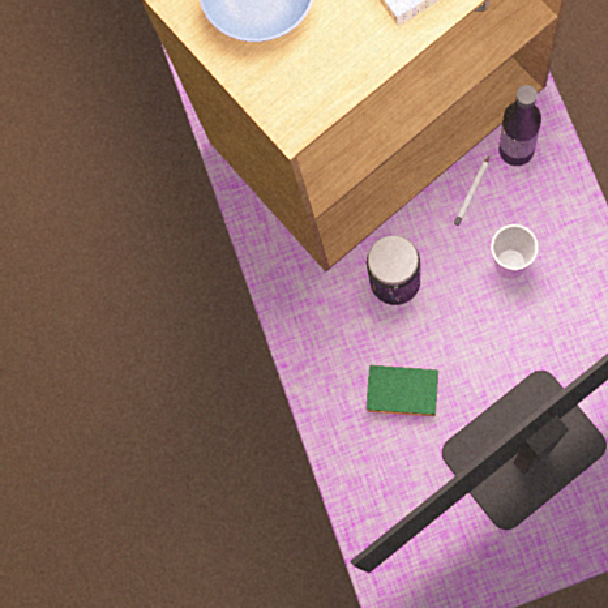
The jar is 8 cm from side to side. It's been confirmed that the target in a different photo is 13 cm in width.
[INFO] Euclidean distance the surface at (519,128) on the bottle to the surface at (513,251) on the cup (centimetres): 22
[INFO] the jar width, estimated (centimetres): 8
